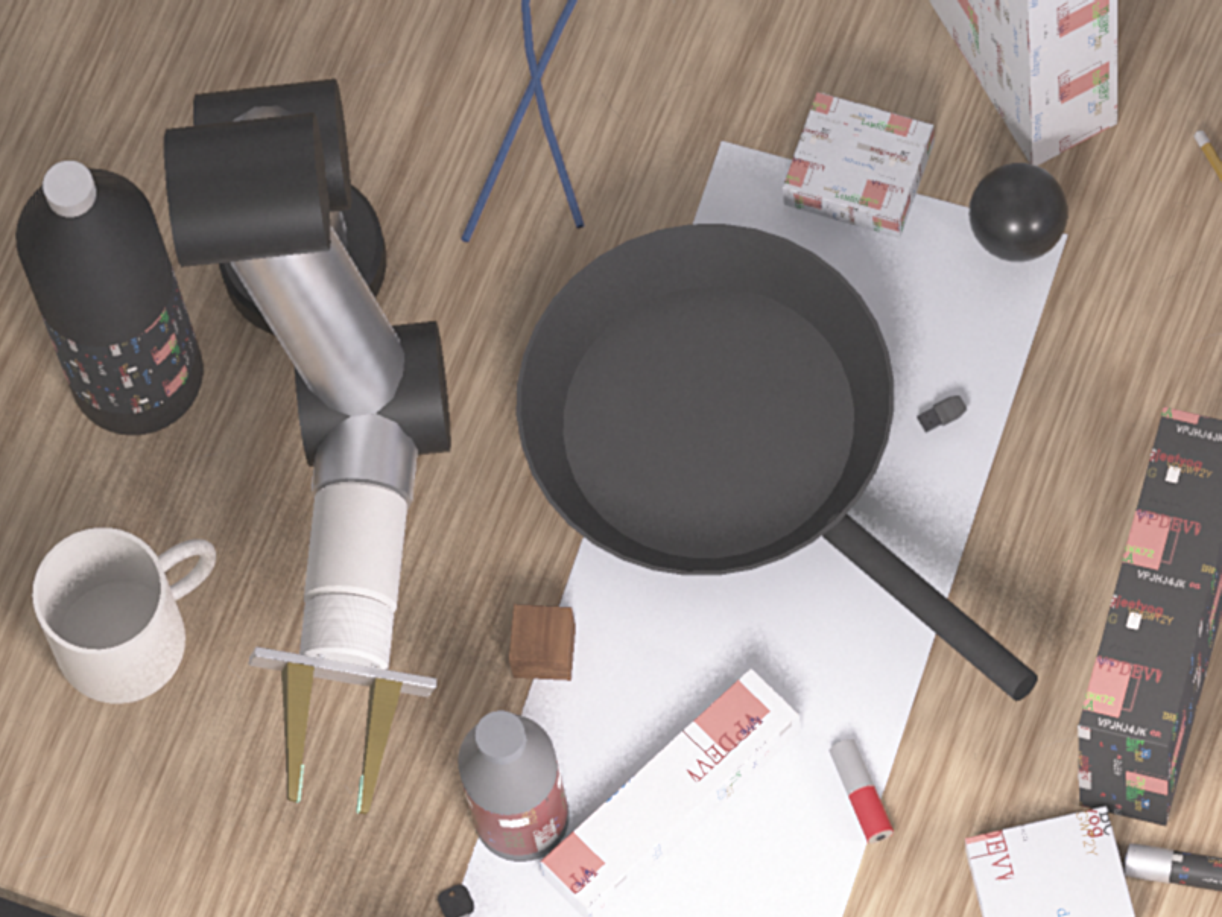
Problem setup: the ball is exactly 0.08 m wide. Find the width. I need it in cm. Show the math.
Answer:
Physical size = 8.0 cm (your figure)
Answer: 8.0 cm
